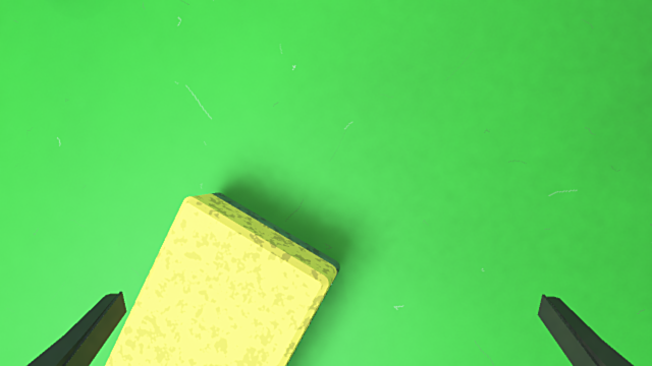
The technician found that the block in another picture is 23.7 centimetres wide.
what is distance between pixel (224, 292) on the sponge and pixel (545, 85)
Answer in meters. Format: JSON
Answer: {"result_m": 0.129}
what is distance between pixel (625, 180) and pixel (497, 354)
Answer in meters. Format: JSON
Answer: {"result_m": 0.073}
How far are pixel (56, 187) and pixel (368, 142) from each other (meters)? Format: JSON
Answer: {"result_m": 0.138}
